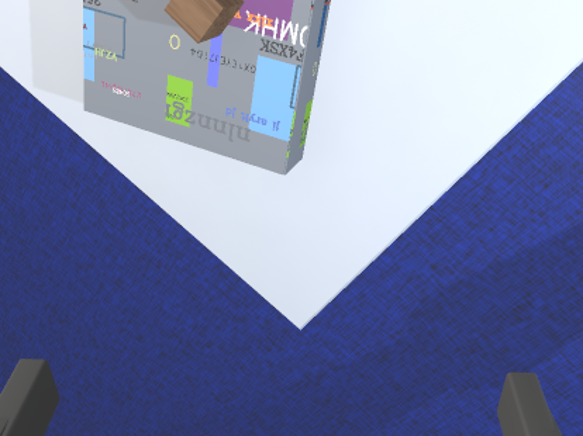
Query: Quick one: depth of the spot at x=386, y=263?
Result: Seen from the camera, the spot at x=386, y=263 lies at a depth of 129.5 centimeters.
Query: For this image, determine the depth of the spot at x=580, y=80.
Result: The spot at x=580, y=80 is at a depth of 100.2 centimeters.
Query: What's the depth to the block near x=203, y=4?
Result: Seen from the camera, the block near x=203, y=4 lies at a depth of 34.3 centimeters.
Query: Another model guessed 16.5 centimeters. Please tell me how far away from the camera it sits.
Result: The camera is separated from the block near x=203, y=4 by 34.3 centimeters.
